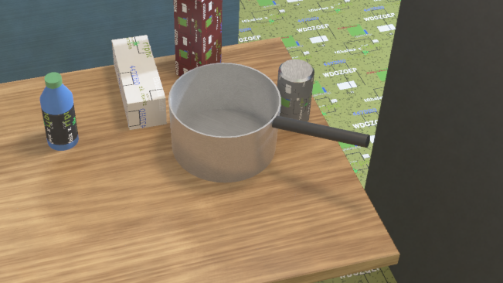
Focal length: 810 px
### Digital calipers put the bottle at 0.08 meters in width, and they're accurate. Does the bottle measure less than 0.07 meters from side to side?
Nope

